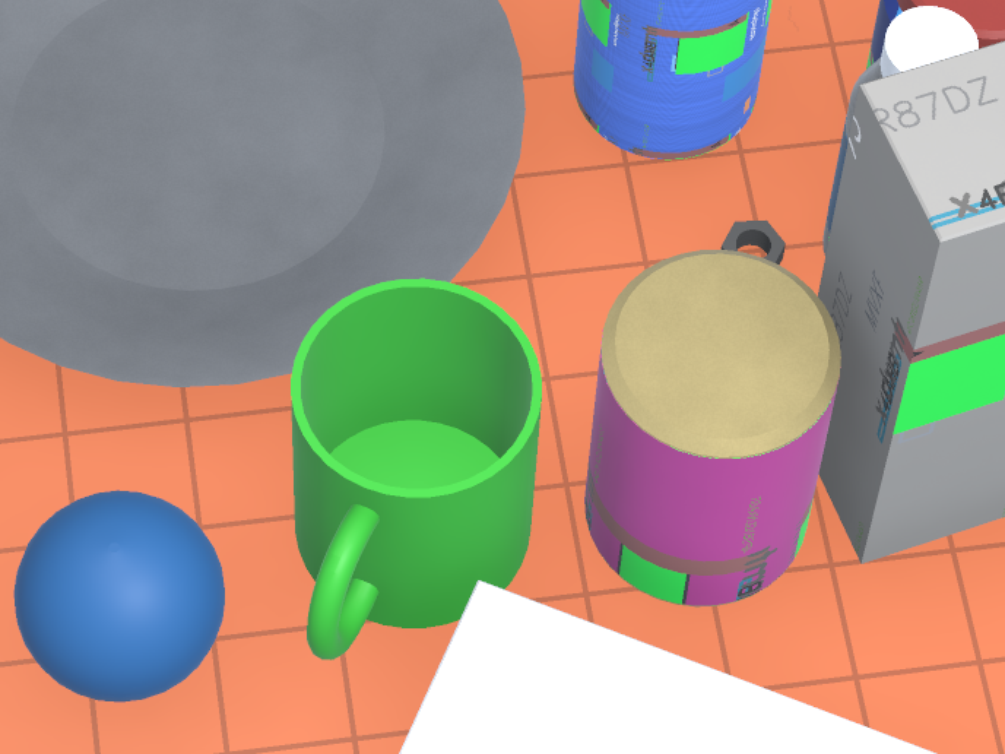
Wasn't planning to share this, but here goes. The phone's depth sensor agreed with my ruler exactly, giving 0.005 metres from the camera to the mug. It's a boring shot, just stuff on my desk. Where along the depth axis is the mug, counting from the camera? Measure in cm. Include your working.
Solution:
0.005 metres can't be right, so I'll go by the picture.
Real span ≈ 7.6 cm
Edge pixels: (294, 471), (535, 464)
Span in pixels = √((535 − 294)² + (471 − 464)²) = 241 px
Focal length ≈ 3810 px
Distance = focal length × real span / span in pixels = 3810 × 7.6 / 241 = 120.1 cm
